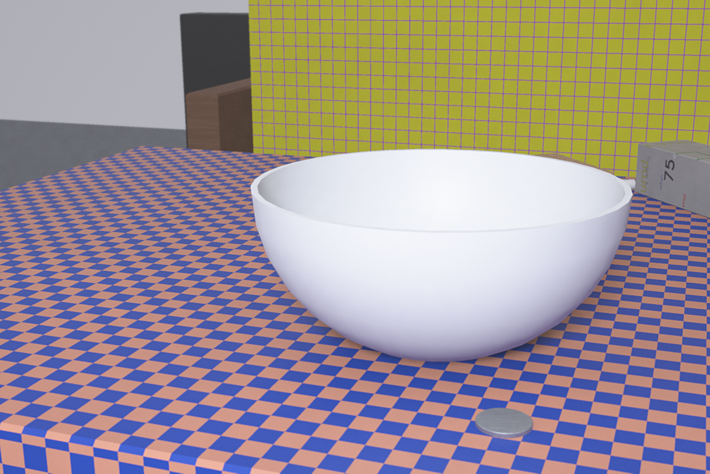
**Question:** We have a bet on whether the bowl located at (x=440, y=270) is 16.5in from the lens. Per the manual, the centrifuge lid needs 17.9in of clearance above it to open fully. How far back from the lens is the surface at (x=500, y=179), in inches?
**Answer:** 20in.

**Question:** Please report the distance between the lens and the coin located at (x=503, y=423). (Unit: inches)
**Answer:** 14.1in.

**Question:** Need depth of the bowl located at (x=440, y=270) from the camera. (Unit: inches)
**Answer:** 14.1in.

